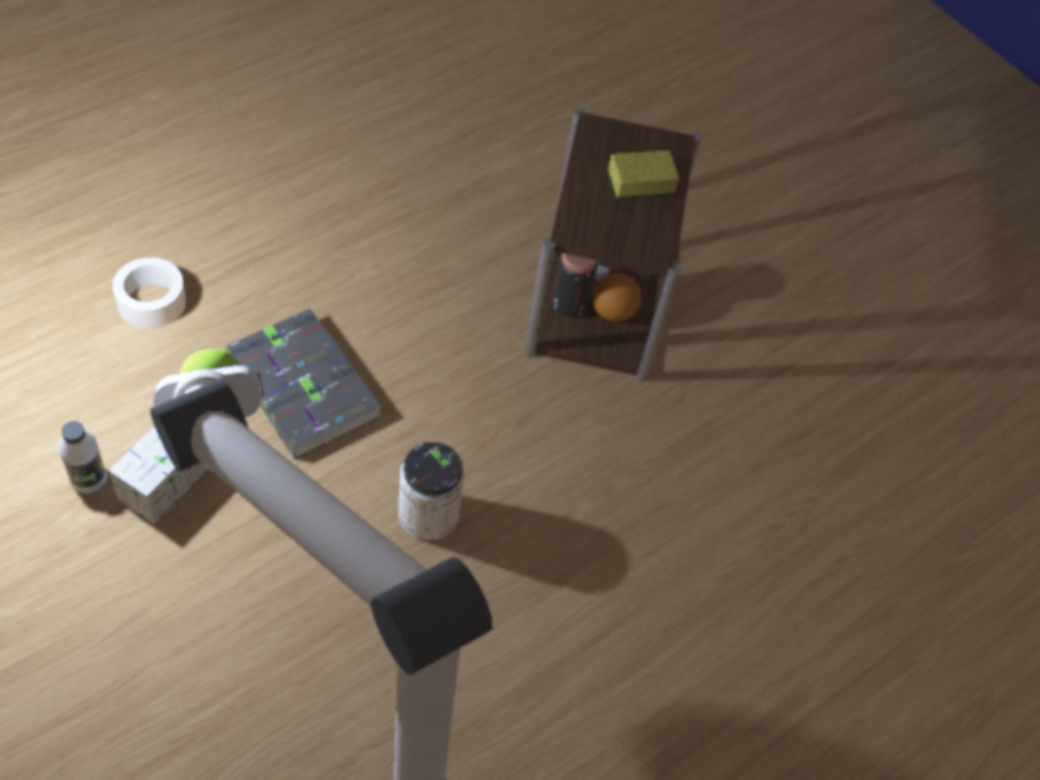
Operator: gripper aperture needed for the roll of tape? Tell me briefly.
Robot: Just about 0.1 meters.
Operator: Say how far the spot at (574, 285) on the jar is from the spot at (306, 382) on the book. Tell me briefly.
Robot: 0.44 meters or so.
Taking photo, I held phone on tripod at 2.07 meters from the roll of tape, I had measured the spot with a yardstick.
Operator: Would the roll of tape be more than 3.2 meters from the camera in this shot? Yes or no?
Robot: No
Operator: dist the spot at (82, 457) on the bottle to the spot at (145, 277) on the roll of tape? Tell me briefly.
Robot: Straight line: 0.39 meters.
